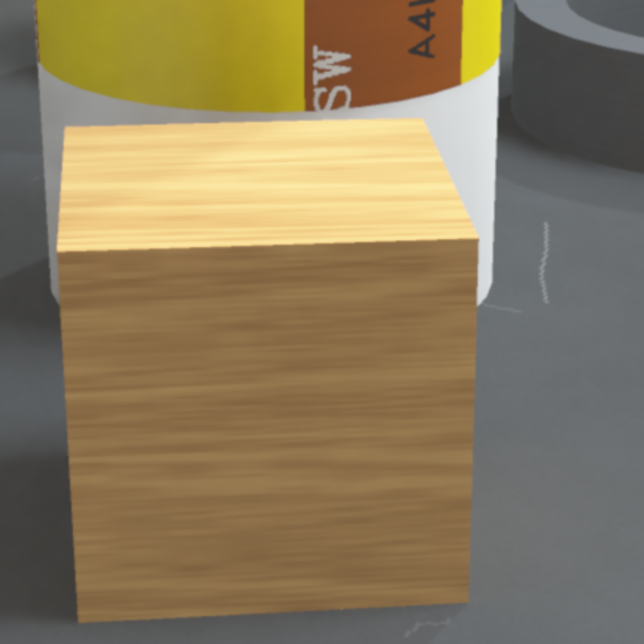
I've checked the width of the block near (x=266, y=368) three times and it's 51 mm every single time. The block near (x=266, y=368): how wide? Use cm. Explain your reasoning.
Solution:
Actual size ≈ 5.1 cm, as given
No estimate is needed, so the answer is 5.1 cm.
